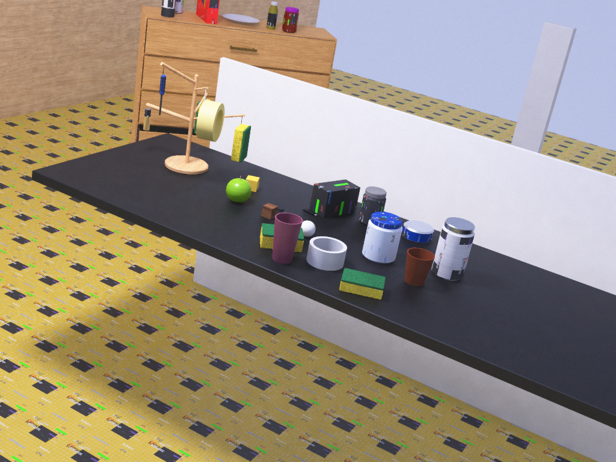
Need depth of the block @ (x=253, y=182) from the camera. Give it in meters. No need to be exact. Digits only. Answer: 2.4
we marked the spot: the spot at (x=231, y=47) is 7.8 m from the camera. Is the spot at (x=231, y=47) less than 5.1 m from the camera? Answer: no
